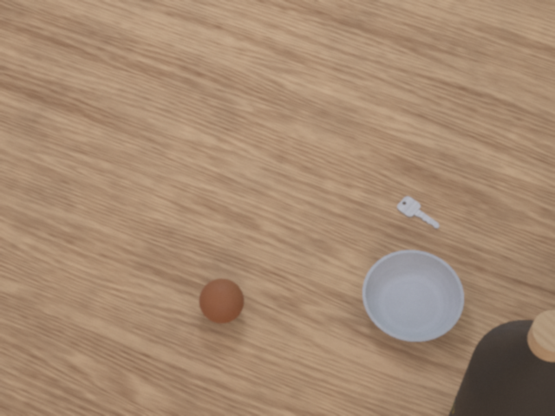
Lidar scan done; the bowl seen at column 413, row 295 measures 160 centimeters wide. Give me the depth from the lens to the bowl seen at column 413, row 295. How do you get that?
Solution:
160 centimeters can't be right, so I'll go by the picture.
True span ≈ 9.5 cm
Edge pixels: (362, 295), (463, 295)
Apparent span = 463 − 362 = 101 px
Focal length ≈ 1110 px
Depth = focal length × true span ÷ apparent span = 1110 × 9.5 ÷ 101 = 104.4 cm
